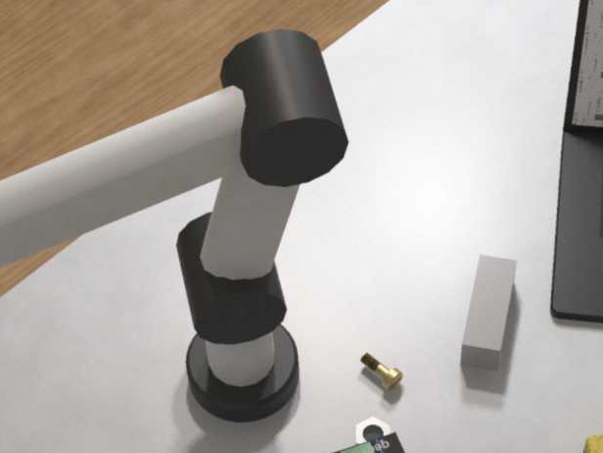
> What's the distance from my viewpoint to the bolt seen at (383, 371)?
Approximately 159 centimetres
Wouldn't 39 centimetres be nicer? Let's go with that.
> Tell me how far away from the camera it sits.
Approximately 159 centimetres
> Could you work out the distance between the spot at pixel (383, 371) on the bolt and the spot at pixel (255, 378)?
Approximately 13 centimetres
